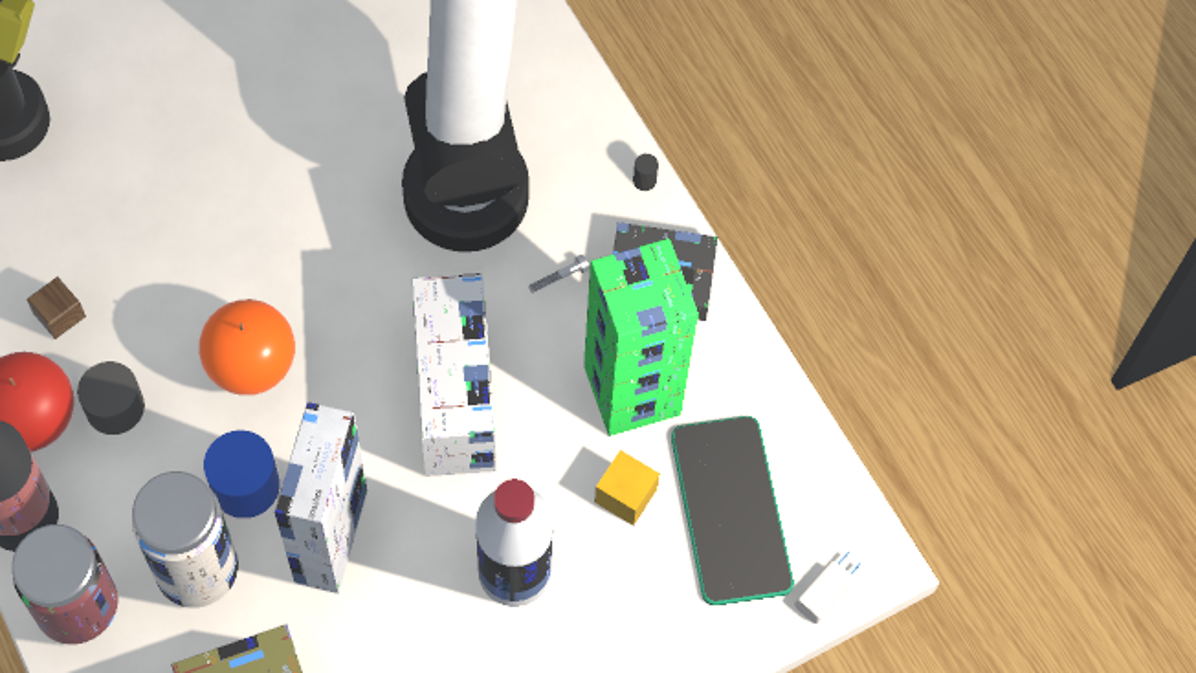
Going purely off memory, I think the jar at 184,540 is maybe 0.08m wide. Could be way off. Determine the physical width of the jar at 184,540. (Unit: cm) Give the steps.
Depth: about 169.0 cm
Endpoints: (143, 553), (226, 525)
Size in the image = sqrt((226 - 143)^2 + (553 - 525)^2) = 88 px
Focal length: about 2240 px
True size = depth * size in the image / focal length = 169.0 * 88 / 2240 = 6.6 cm
